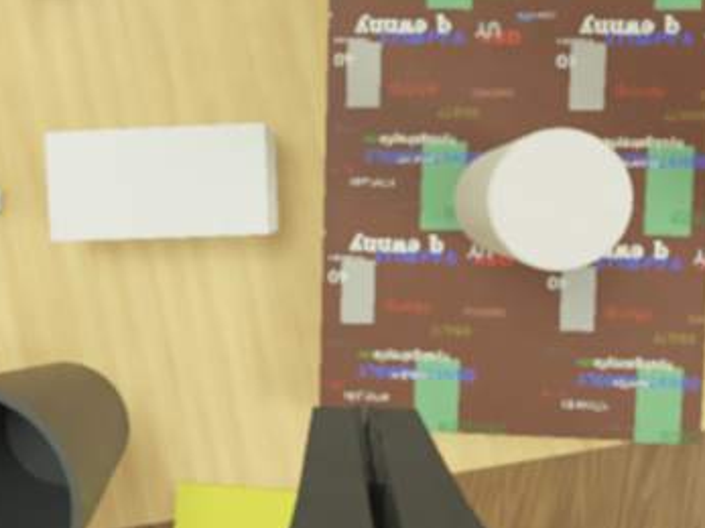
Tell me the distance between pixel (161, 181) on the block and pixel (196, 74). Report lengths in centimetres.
Approx. 6.3 centimetres.
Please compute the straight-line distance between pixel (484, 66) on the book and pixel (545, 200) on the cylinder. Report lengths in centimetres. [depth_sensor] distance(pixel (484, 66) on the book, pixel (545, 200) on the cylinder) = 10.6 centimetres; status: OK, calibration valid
10.6 centimetres.
